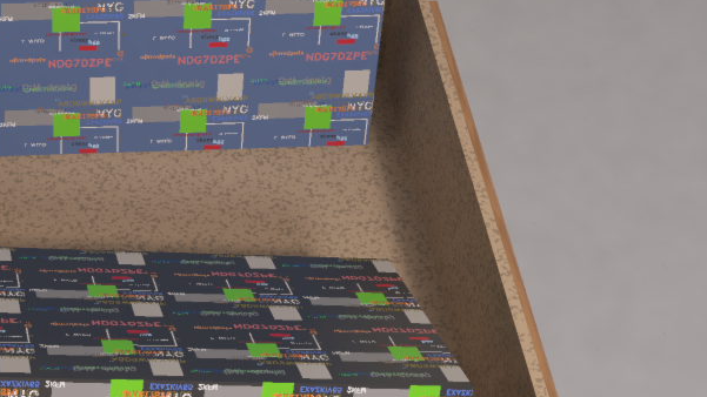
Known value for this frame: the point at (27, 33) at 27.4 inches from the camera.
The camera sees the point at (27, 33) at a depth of 27.4 inches.
